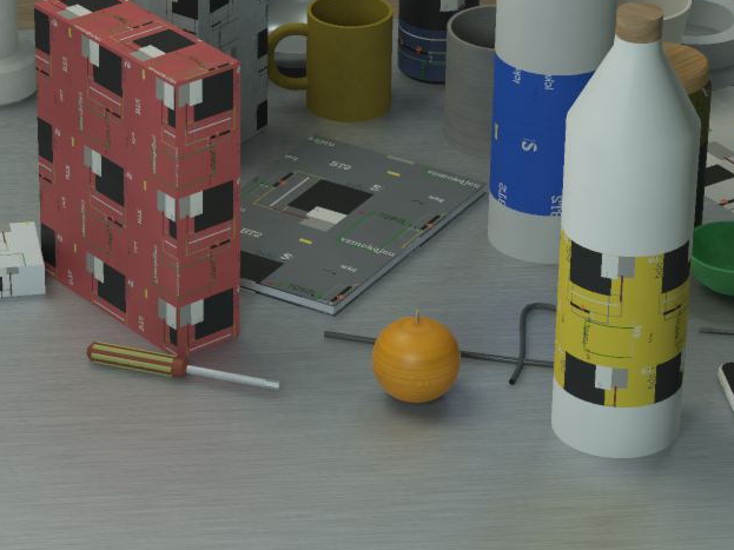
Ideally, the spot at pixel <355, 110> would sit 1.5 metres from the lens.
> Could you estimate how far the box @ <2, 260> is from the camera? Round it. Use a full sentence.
The box @ <2, 260> has a depth from the camera of 2.6 metres.
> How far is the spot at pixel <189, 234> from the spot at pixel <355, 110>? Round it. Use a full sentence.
The Euclidean distance from the spot at pixel <189, 234> to the spot at pixel <355, 110> measures 0.4 metres.
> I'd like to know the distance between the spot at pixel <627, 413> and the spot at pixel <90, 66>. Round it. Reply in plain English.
Straight-line distance, the spot at pixel <627, 413> to the spot at pixel <90, 66>: 0.4 metres.
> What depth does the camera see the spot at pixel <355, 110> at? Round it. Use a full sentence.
The distance between the lens and the spot at pixel <355, 110> is 2.8 metres.
